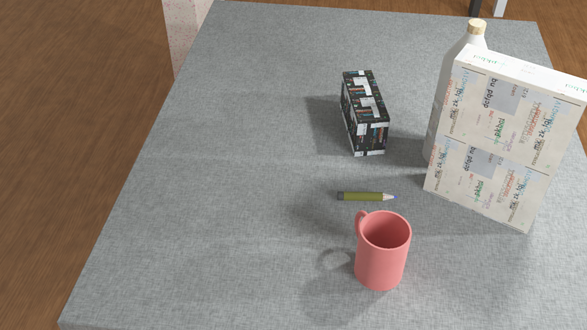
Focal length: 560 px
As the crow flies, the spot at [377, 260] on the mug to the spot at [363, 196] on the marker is 211 millimeters.
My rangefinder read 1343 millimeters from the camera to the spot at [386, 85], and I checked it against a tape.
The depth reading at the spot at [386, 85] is 1343 millimeters.
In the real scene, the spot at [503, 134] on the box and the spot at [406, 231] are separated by 226 millimeters, point to point.
